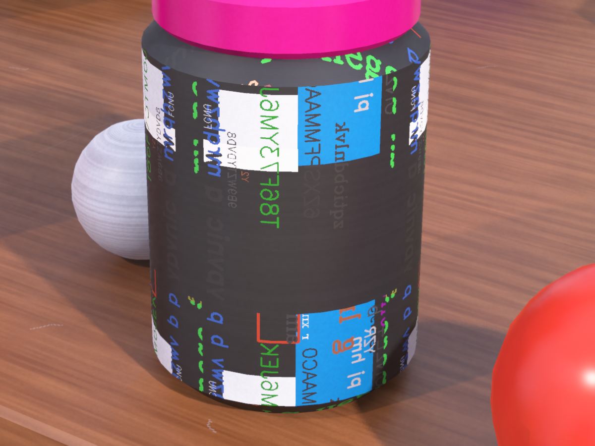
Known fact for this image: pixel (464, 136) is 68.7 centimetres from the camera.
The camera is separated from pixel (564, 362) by 39.3 centimetres.
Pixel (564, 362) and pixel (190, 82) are 13 centimetres apart.
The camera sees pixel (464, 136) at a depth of 68.7 centimetres.
